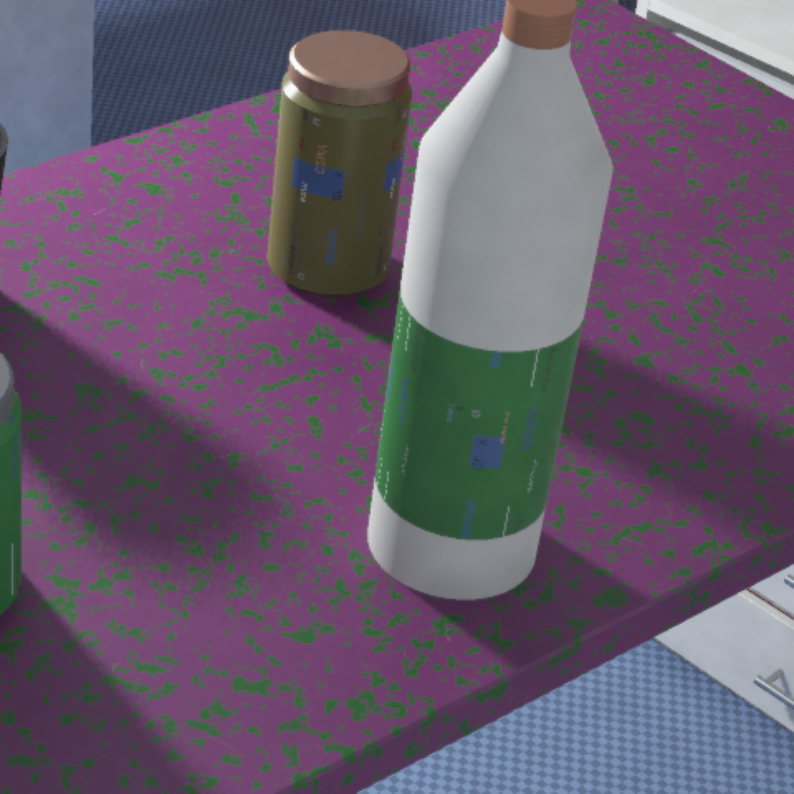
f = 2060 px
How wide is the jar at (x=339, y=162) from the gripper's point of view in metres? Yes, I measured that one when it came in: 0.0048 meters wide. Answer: That 0.0048 meters doesn't fit this picture. I'd estimate 0.074 meters.
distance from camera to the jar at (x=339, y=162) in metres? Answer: 1.197 meters
